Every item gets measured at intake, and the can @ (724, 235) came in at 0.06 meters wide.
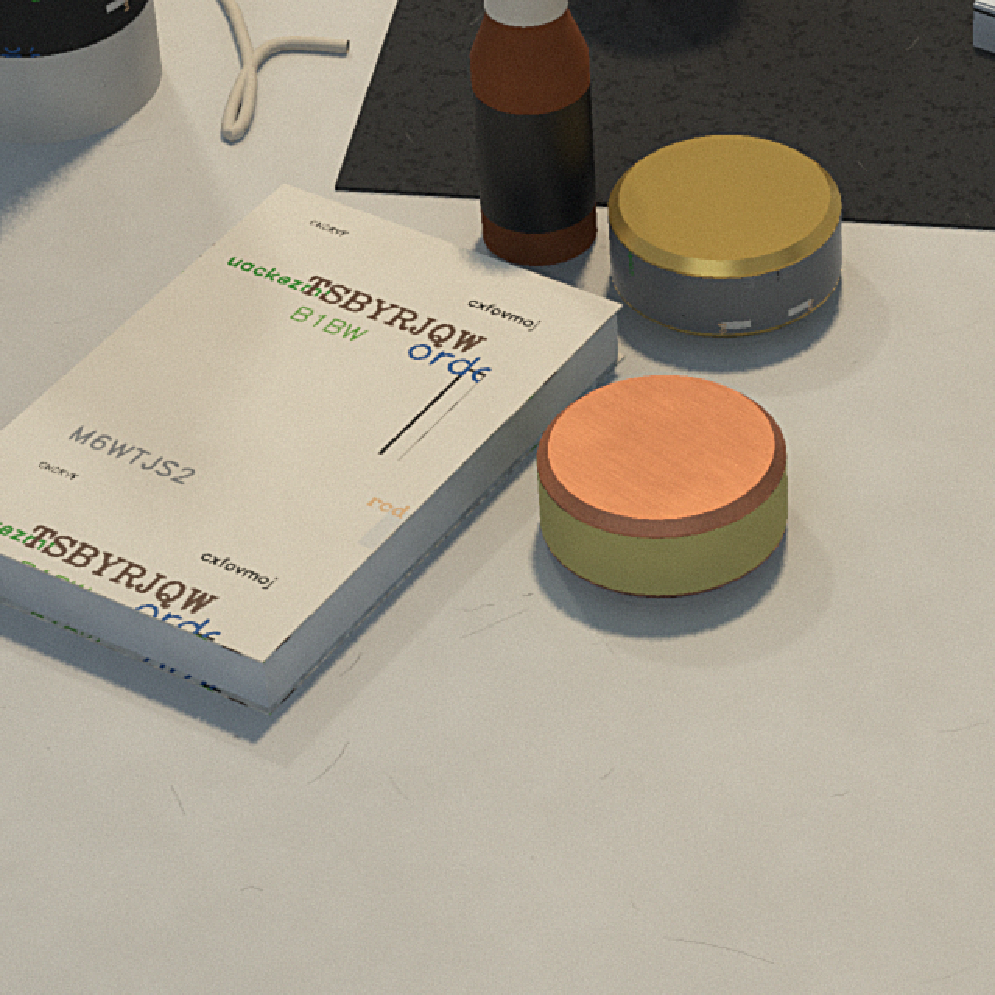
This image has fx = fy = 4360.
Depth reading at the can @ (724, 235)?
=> The depth is 1.12 meters.
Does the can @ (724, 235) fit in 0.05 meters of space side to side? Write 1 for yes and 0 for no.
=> 0
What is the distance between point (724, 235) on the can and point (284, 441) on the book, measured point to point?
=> I get 0.13 meters.
